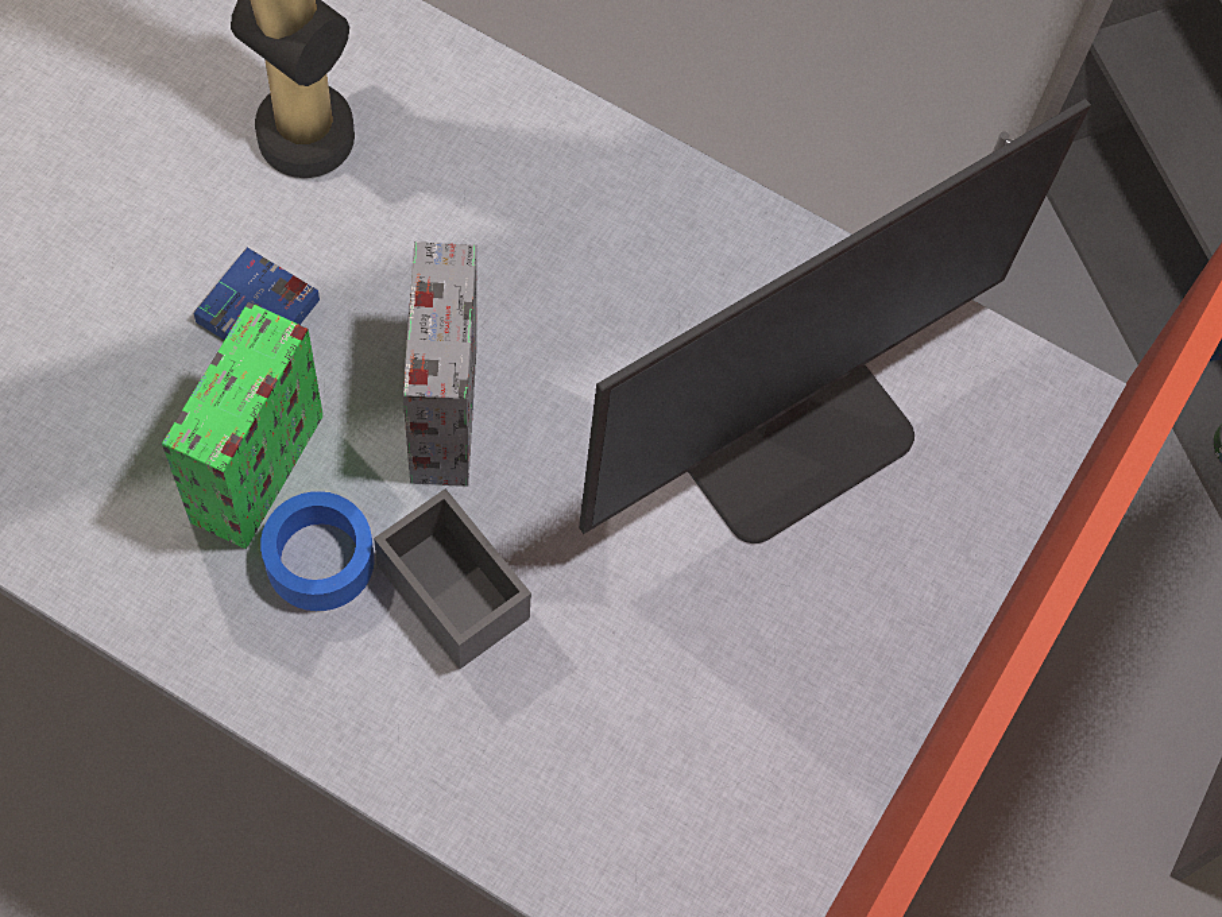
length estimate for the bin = 0.15 meters
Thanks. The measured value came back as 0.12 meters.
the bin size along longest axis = 0.12 meters
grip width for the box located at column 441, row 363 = 0.05 meters
